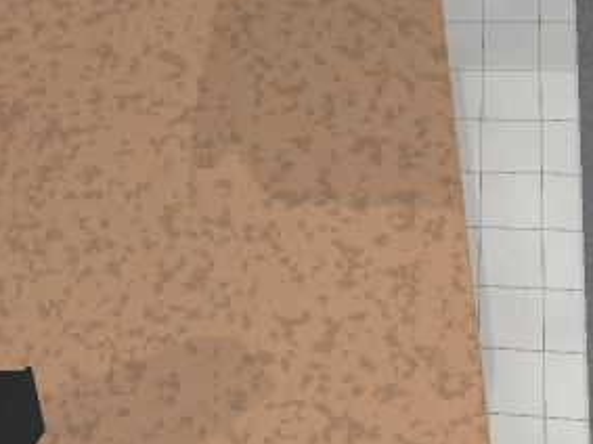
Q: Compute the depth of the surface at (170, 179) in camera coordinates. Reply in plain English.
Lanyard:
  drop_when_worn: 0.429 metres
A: Seen from the camera, the surface at (170, 179) lies at a depth of 0.187 metres.
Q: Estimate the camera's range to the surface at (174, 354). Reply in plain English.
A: The camera is separated from the surface at (174, 354) by 0.169 metres.
